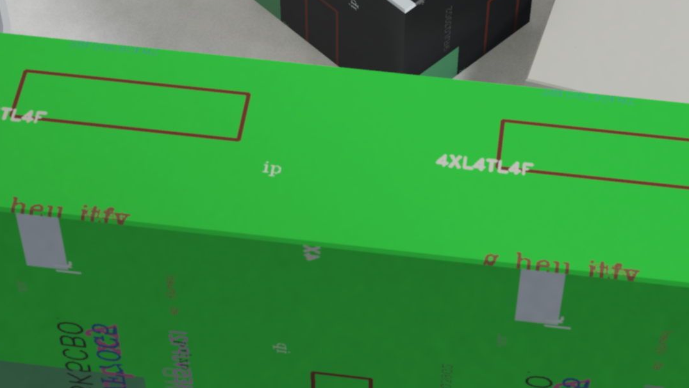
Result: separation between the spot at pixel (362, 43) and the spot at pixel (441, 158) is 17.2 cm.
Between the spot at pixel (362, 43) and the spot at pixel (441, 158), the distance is 17.2 cm.
